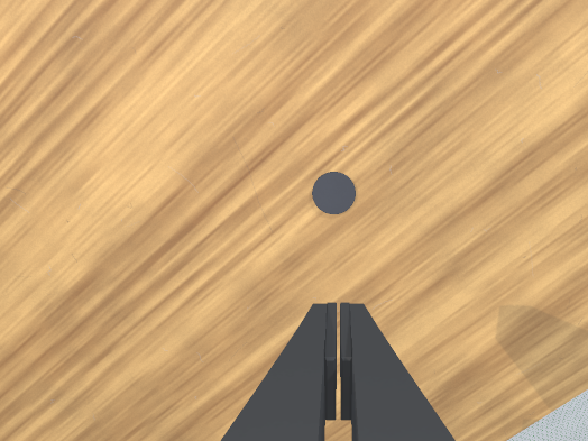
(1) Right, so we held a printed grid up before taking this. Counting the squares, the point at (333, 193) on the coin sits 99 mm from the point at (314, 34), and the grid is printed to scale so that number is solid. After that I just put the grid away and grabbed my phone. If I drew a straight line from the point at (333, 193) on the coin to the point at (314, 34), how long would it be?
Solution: The 3D distance between the point at (333, 193) on the coin and the point at (314, 34) comes to 99 mm.
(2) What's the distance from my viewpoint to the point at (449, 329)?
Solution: The depth at the point at (449, 329) is 316 mm.
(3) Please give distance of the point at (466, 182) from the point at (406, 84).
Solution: Measured point to point, the point at (466, 182) and the point at (406, 84) are 74 mm apart.
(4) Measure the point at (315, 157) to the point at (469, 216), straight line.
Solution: The direct distance between the point at (315, 157) and the point at (469, 216) works out to 110 mm.
